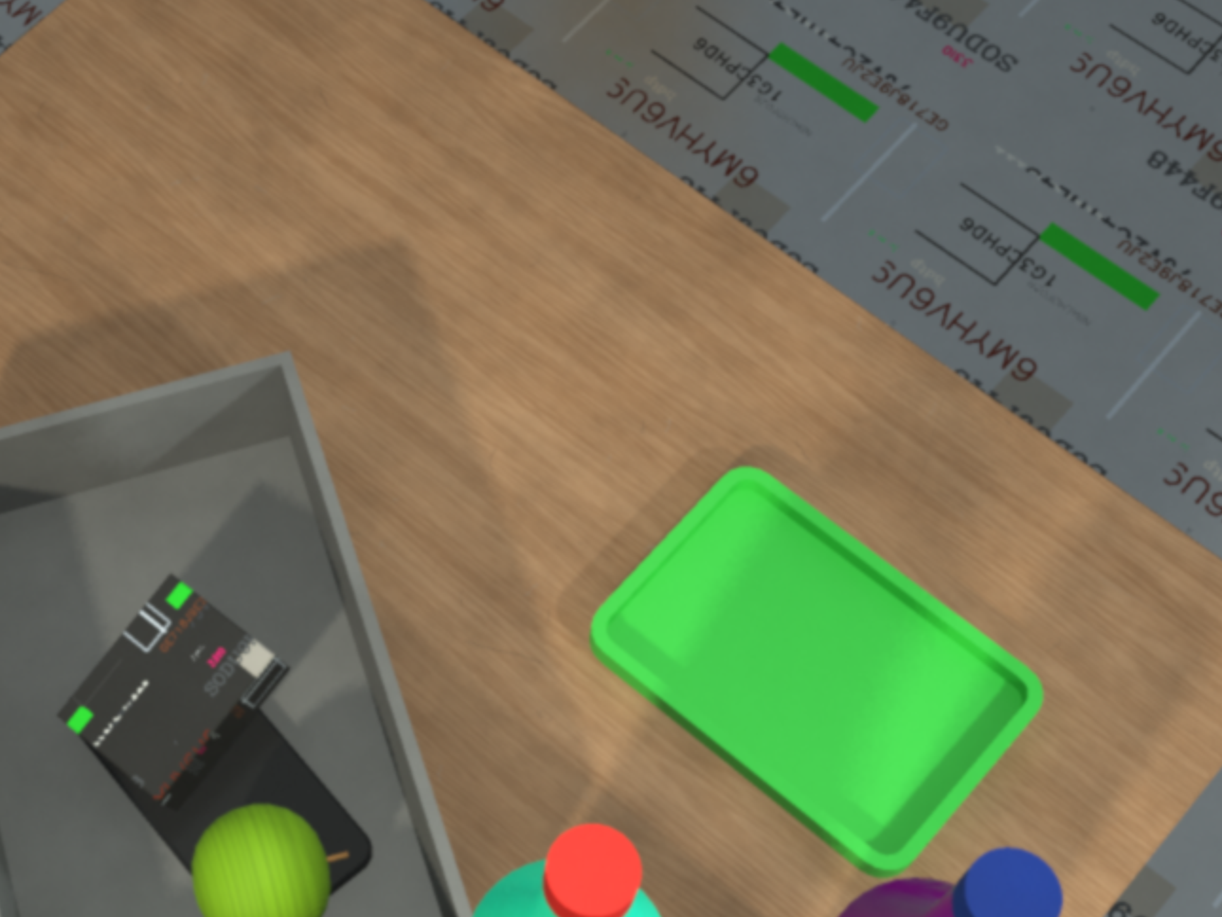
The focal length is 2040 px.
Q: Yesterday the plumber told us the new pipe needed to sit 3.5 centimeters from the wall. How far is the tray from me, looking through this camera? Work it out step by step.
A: Real span ≈ 18.7 cm
Edge pixels: (662, 542), (970, 790)
Span in pixels = √((970 - 662)² + (790 - 542)²) = 395 px
Distance from the camera = focal length · real span / span in pixels = 2040 · 18.7 / 395 = 96.6 cm
